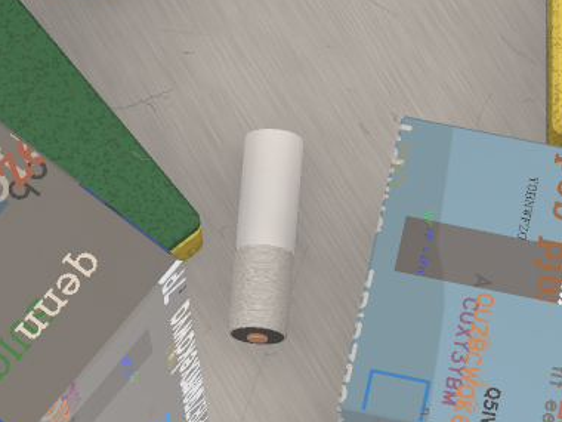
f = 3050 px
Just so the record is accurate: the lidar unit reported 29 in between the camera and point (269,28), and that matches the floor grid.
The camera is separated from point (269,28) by 29 in.
